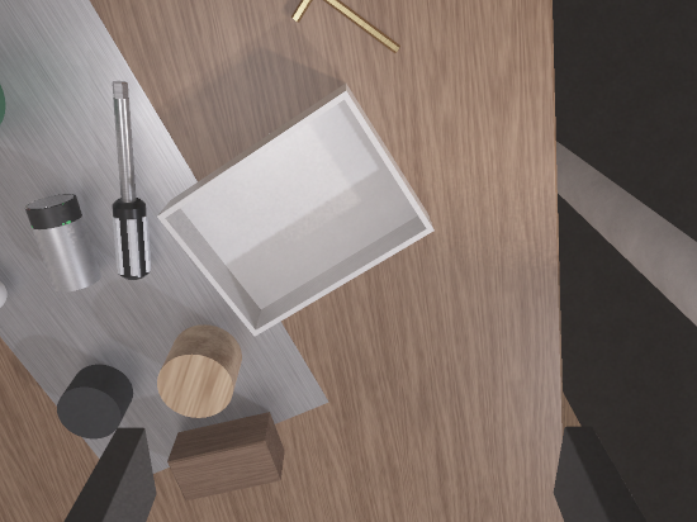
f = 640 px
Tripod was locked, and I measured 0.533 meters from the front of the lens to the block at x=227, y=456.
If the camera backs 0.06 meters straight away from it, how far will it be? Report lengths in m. 0.593 meters
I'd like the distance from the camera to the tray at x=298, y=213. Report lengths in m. about 0.49 meters
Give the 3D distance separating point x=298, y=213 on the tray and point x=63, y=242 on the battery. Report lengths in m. about 0.172 meters
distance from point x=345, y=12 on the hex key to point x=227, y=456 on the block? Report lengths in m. about 0.36 meters
